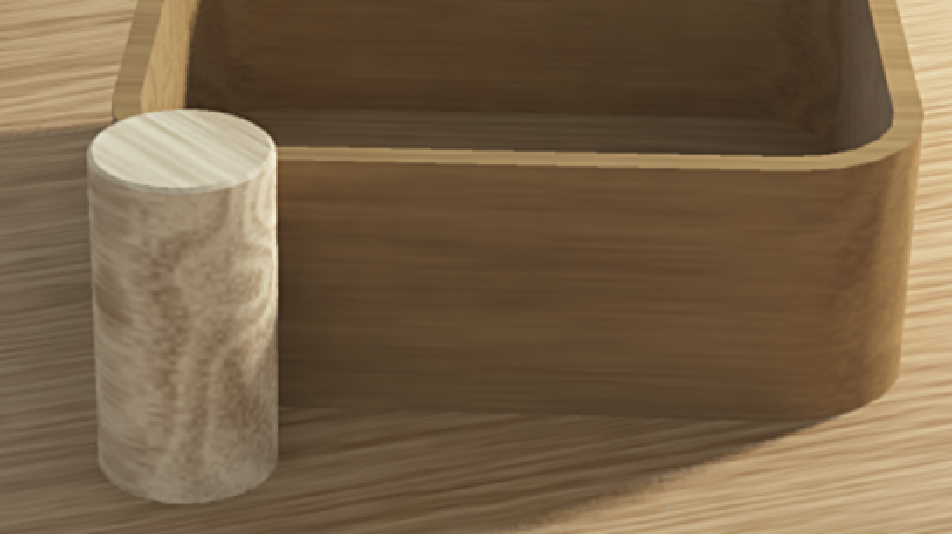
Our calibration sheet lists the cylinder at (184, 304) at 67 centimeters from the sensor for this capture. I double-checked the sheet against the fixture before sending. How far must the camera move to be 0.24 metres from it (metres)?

0.43 metres.

